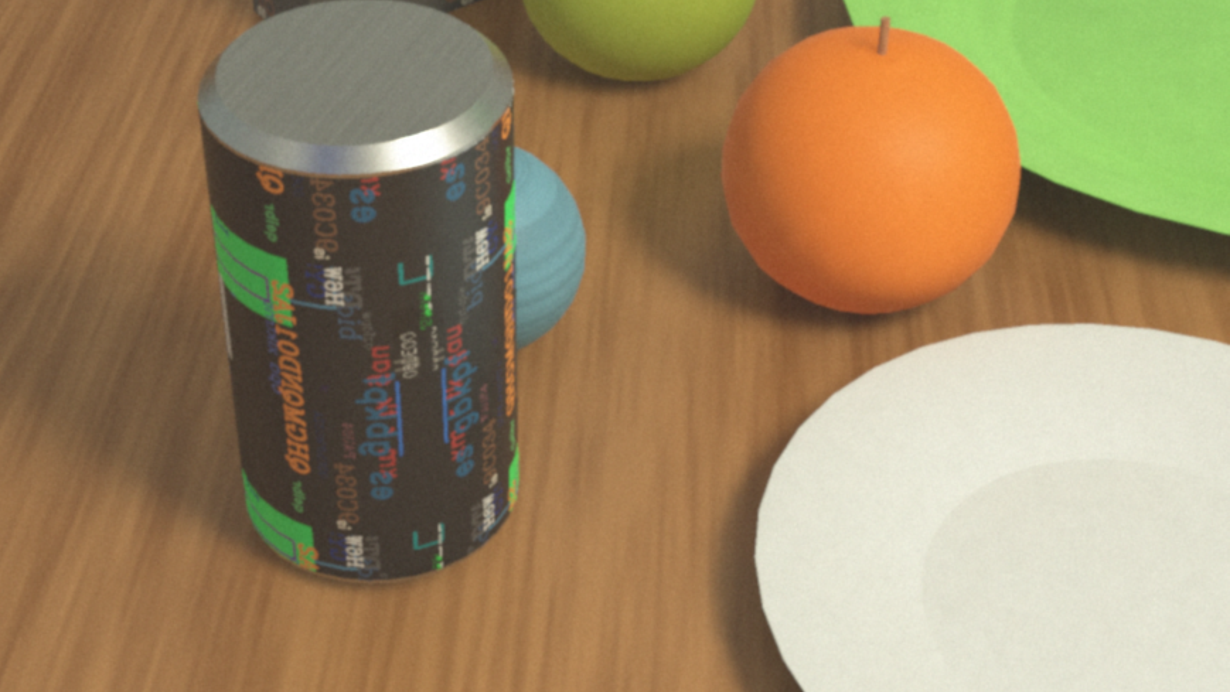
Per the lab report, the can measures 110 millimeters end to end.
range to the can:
349 millimeters.
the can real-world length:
110 millimeters.
